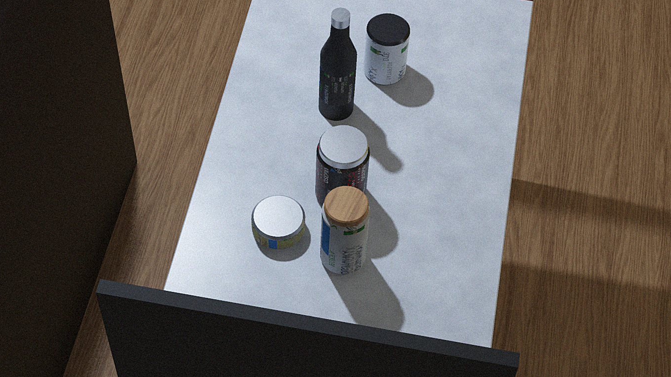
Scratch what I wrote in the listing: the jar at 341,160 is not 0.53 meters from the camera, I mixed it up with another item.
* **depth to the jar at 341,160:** 1.84 meters
